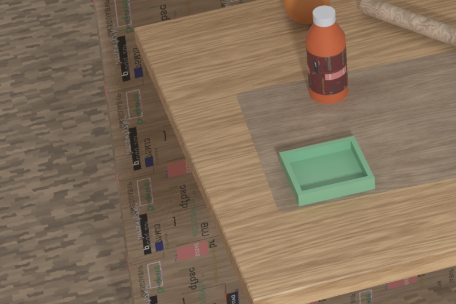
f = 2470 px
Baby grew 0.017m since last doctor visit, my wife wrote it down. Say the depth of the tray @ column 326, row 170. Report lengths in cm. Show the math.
Actual size ≈ 10.6 cm
Opposite edges: (287, 179), (366, 161)
Apparent size = √((366 - 287)² + (179 - 161)²) = 81 px
Depth = focal length × actual size / apparent size = 2470 × 10.6 / 81 = 323.2 cm
